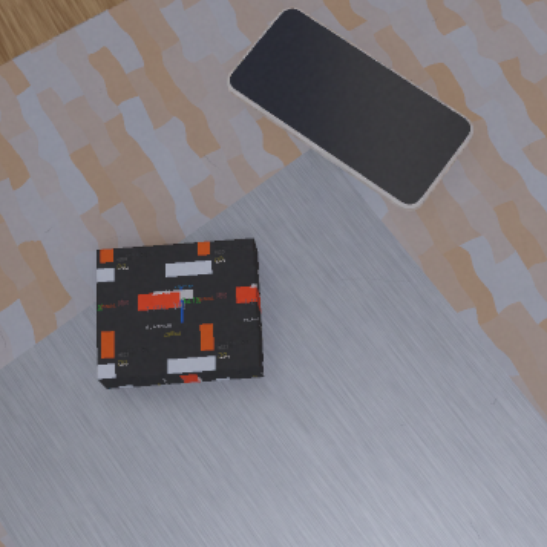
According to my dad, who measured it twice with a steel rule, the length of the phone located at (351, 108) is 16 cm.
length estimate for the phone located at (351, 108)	16 cm
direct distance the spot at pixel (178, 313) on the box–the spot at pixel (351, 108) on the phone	18.4 cm
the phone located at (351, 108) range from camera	87.4 cm
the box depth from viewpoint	80.2 cm
